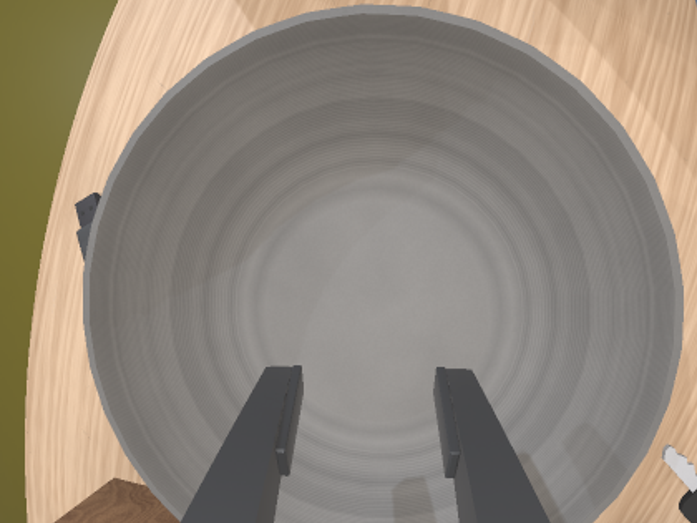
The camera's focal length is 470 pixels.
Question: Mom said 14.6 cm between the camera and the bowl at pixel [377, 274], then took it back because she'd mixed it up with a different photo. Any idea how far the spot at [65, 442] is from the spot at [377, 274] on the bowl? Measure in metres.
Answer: 0.176m.

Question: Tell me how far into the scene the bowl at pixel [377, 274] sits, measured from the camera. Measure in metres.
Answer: 0.158m.

